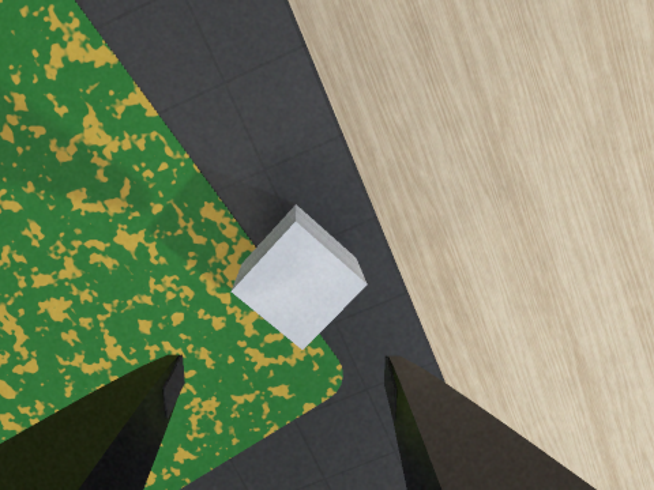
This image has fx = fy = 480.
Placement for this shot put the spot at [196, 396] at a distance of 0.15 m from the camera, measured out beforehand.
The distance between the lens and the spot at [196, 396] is 0.15 m.
